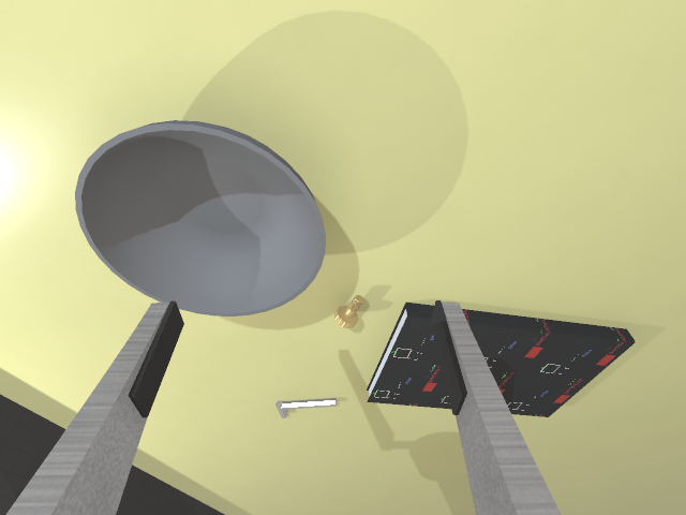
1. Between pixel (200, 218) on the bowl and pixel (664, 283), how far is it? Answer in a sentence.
The segment joining pixel (200, 218) on the bowl and pixel (664, 283) has a length of 35.5 cm.
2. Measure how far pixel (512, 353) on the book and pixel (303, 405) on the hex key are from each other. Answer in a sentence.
Pixel (512, 353) on the book and pixel (303, 405) on the hex key are 22 cm apart.
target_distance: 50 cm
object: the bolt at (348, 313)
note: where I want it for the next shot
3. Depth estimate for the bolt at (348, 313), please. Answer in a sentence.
In camera coordinates, the bolt at (348, 313) has a depth of 30.5 cm.
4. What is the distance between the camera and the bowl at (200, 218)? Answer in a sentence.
Along the camera's viewing axis, the bowl at (200, 218) is 25.2 cm out.
